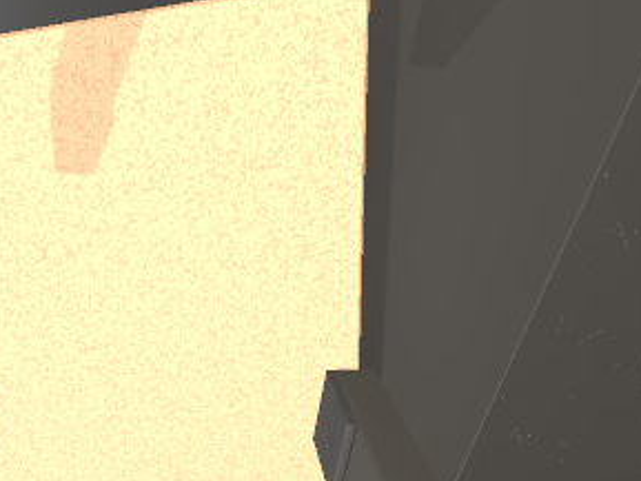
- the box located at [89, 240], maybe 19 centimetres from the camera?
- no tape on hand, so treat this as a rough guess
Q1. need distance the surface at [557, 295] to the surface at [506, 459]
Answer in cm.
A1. 33.1

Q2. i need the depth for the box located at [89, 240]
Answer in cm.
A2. 14.8

